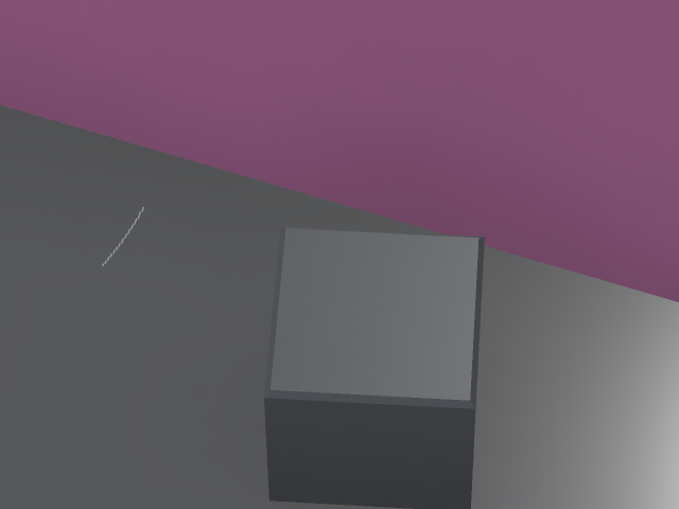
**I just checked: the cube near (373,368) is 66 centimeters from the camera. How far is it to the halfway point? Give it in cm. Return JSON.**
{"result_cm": 33}

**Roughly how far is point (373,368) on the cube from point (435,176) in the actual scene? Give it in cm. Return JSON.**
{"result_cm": 7.2}

